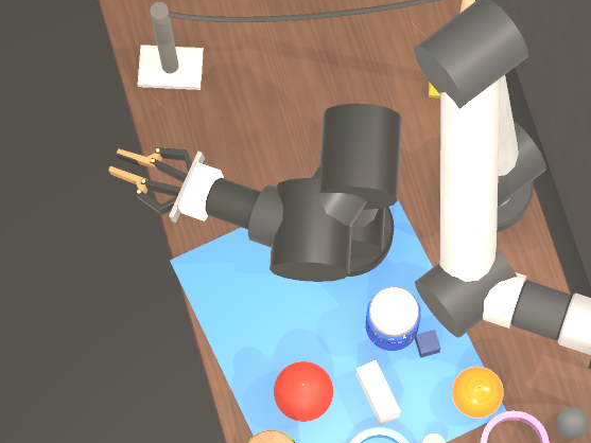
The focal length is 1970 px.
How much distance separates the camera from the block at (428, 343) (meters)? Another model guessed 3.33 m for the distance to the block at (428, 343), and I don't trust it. 2.7
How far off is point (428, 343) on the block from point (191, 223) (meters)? 0.38
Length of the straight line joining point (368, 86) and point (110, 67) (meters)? 1.12
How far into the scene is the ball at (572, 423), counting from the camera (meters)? 2.65
